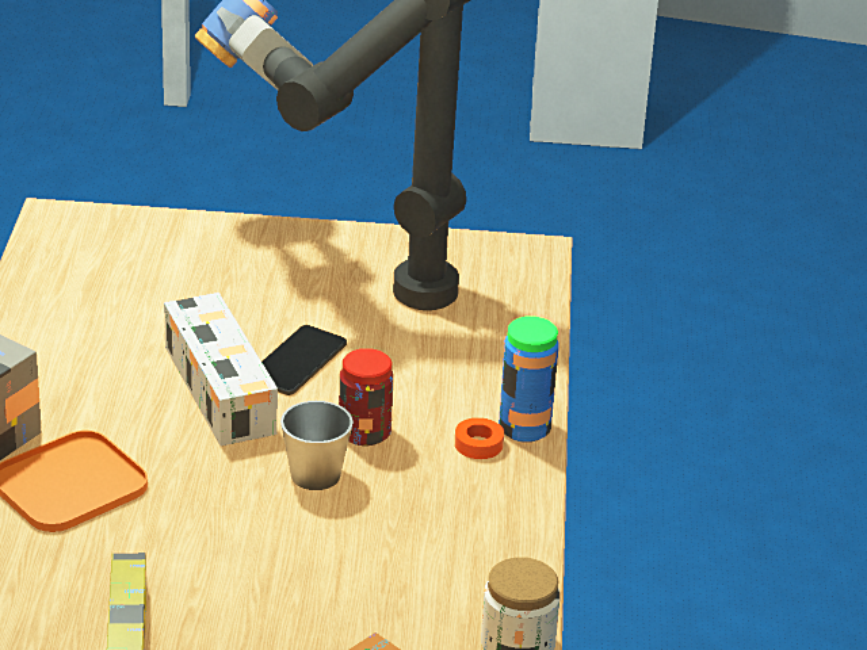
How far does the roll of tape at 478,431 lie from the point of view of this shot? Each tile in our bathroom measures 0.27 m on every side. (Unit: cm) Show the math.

Physical size ≈ 5.8 cm
Endpoints: (455, 438), (503, 438)
Size in pixels = 503 - 455 = 48 px
Focal length ≈ 2290 px
Depth = focal length × physical size / size in pixels = 2290 × 5.8 / 48 = 276.7 cm
